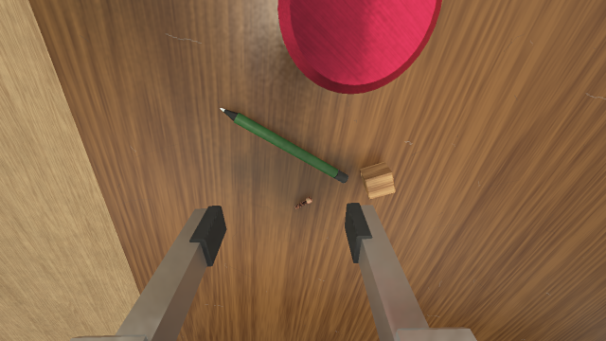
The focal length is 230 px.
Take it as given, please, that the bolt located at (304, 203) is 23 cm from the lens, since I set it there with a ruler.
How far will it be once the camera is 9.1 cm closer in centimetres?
13.9 cm
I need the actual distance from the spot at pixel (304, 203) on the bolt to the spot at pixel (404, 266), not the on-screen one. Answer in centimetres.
about 16.7 cm
